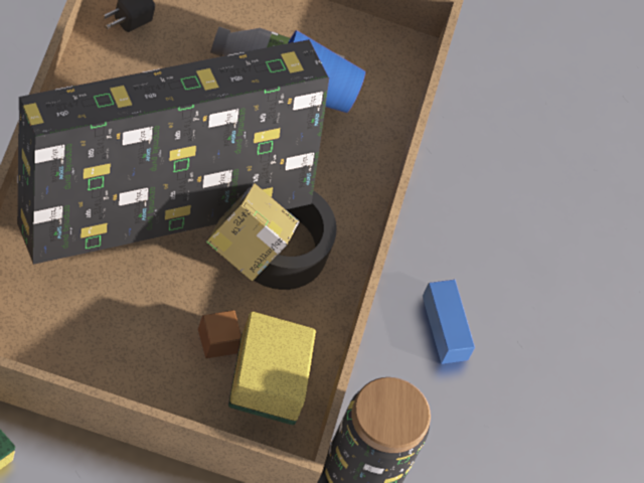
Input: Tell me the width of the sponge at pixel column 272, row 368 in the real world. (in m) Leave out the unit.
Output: 0.07
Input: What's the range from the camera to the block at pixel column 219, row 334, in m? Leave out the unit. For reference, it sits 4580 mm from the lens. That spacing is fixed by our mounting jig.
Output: 4.58
